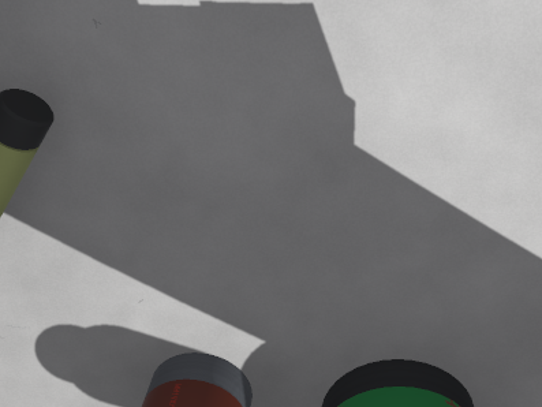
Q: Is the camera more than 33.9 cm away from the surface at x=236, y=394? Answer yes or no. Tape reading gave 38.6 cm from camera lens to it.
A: yes
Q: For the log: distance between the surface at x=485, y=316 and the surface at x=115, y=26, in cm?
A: 22.7
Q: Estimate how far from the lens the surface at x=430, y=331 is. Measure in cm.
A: 37.2
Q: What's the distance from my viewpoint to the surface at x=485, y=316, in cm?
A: 36.4
